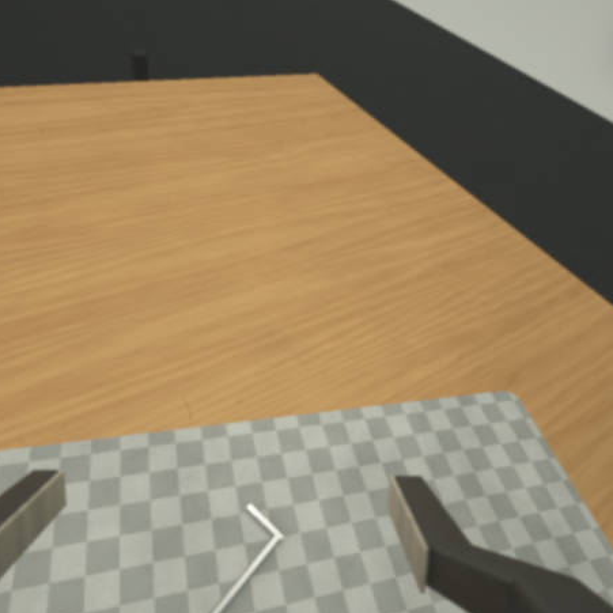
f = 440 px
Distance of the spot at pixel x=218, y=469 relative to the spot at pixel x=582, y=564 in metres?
Around 0.181 metres

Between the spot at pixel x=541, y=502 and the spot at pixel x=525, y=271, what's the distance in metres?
Around 0.202 metres

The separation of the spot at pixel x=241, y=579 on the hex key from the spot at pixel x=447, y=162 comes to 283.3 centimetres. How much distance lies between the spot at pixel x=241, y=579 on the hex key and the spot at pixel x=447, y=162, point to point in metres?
2.833 metres

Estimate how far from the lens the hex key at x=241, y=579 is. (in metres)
Around 0.172 metres

